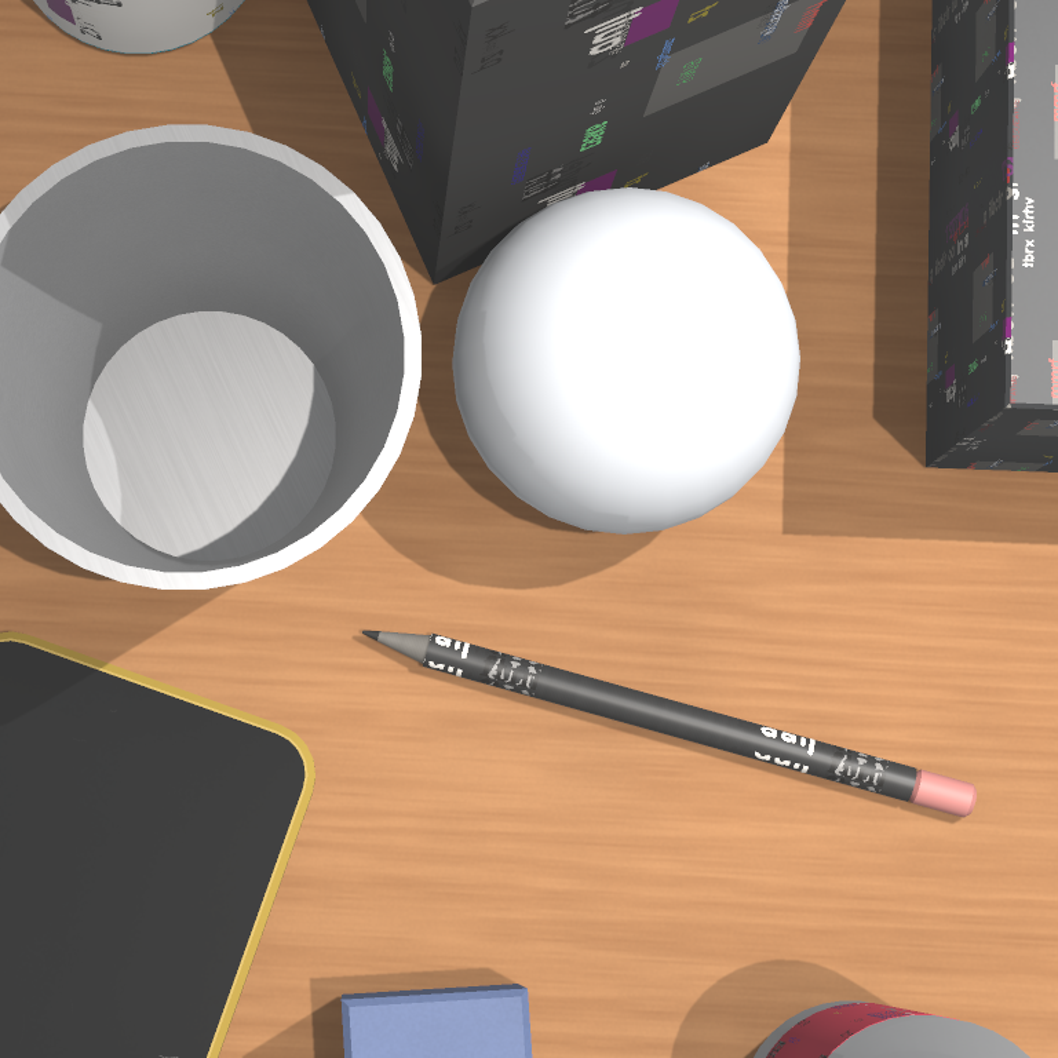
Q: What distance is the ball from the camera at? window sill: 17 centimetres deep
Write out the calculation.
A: Actual size ≈ 6.5 cm
Edge pixels: (503, 482), (747, 238)
Size in the image = √((747 - 503)² + (482 - 238)²) = 345 px
Focal length ≈ 2930 px
Distance from the camera = focal length · actual size / size in the image = 2930 · 6.5 / 345 = 55.2 cm
